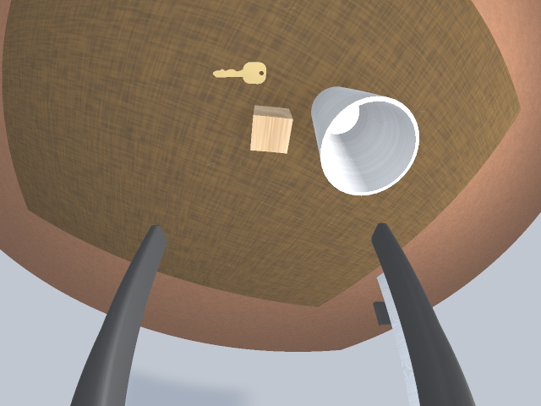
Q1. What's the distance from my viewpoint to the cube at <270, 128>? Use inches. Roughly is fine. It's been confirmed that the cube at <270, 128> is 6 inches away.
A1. 6 inches

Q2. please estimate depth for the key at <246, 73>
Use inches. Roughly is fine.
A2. 6 inches

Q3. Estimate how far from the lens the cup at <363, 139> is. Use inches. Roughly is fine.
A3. 6 inches

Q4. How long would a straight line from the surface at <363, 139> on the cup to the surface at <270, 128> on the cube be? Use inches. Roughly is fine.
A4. 3 inches

